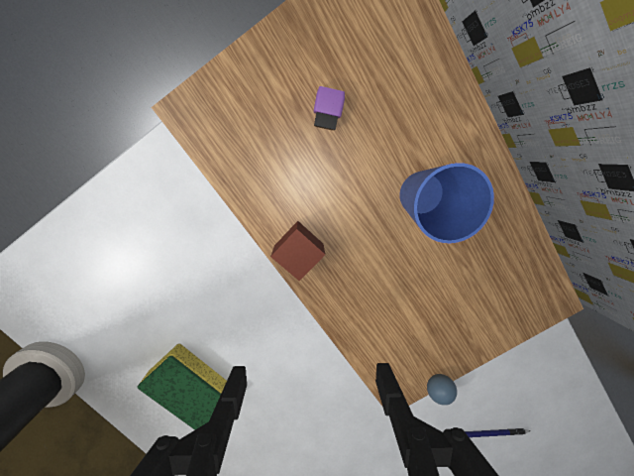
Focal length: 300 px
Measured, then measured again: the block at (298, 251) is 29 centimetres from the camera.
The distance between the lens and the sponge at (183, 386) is 34 centimetres.
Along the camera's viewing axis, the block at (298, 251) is 29 centimetres out.
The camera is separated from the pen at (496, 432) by 40.4 centimetres.
